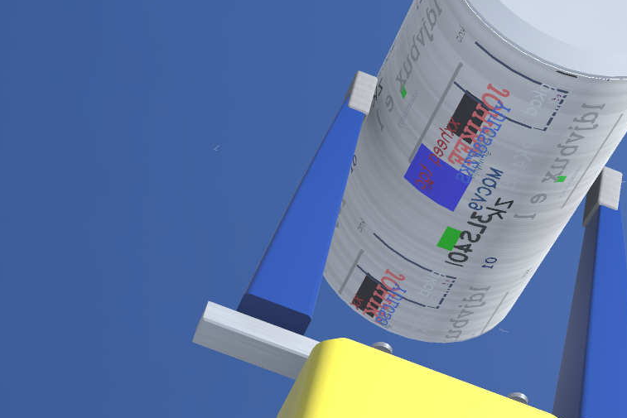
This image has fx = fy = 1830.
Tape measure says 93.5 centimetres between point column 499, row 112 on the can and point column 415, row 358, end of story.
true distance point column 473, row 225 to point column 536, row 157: 3 centimetres
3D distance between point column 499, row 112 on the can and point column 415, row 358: 93.5 centimetres
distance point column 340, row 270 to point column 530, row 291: 87.9 centimetres
